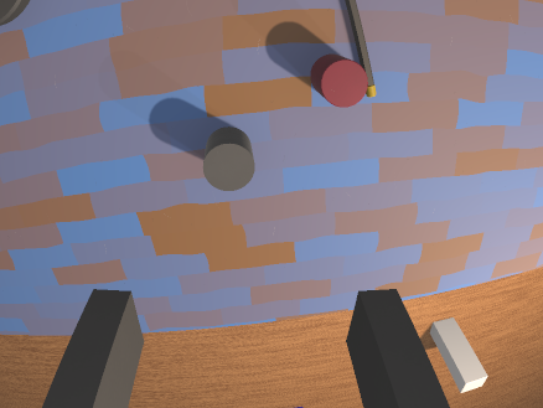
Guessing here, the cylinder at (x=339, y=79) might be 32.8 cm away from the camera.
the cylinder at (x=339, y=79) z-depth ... 28.7 cm.
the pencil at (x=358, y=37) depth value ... 30.1 cm.
